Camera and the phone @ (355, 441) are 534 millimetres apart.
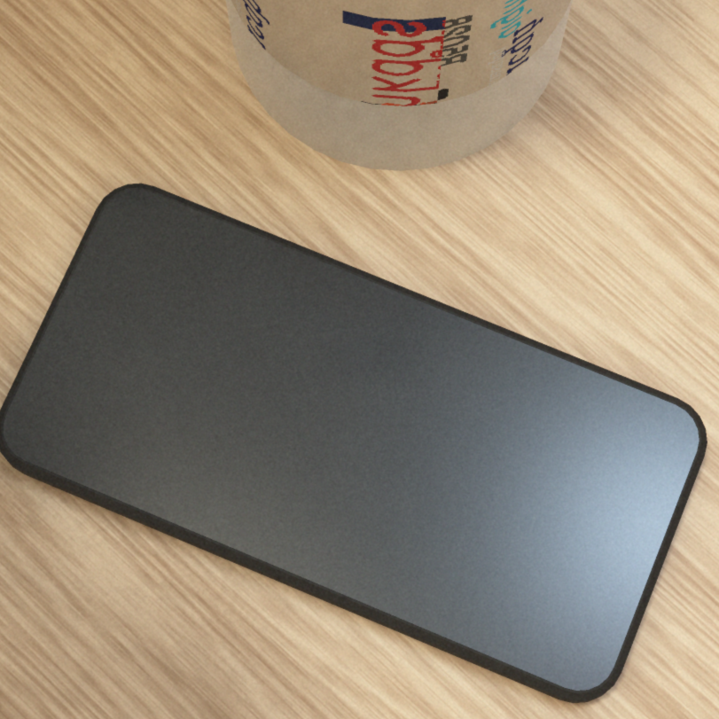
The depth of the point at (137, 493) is 531 millimetres.
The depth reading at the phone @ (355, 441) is 534 millimetres.
